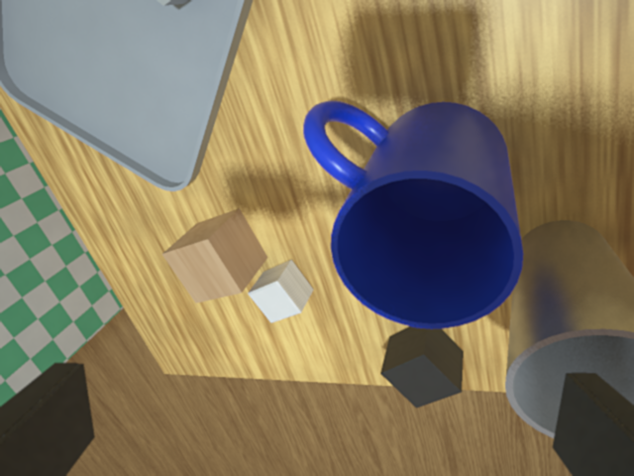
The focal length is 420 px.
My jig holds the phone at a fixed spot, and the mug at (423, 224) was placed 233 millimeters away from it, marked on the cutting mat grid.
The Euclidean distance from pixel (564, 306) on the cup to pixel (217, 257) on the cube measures 181 millimeters.
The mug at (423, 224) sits 233 millimeters from the camera.
